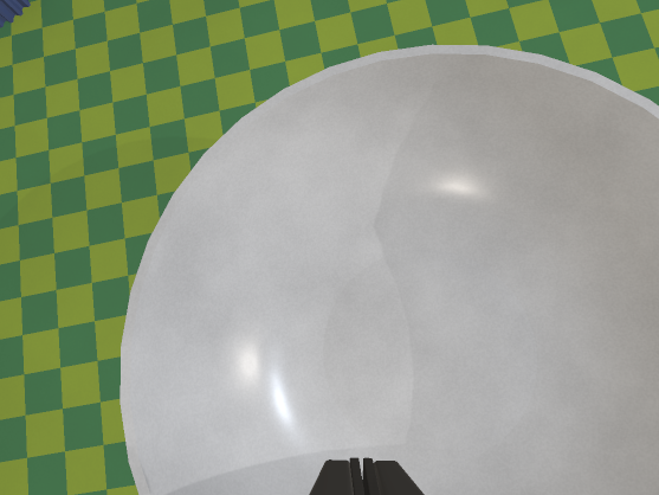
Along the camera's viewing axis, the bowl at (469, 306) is 7.2 in out.
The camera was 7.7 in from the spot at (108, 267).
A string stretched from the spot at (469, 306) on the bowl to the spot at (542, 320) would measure 0.9 in.
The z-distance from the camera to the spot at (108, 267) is 7.7 in.
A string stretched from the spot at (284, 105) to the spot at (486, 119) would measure 2.5 in.
